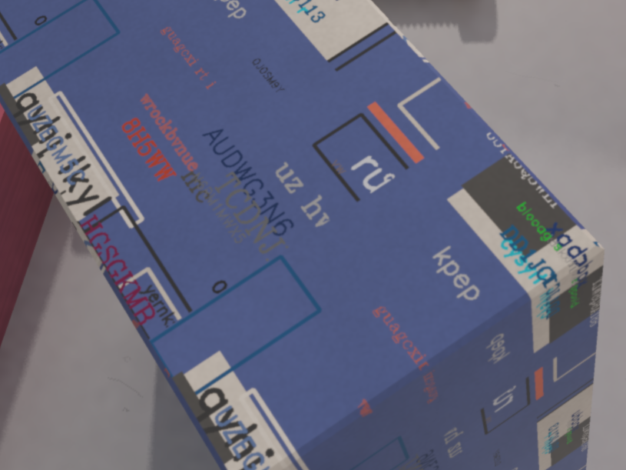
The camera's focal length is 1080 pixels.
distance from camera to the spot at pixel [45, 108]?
6.7 inches
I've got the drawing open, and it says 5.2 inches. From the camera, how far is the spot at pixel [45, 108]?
5.2 inches
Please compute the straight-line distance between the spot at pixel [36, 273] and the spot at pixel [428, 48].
5.3 inches
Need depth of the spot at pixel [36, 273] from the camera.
12.4 inches
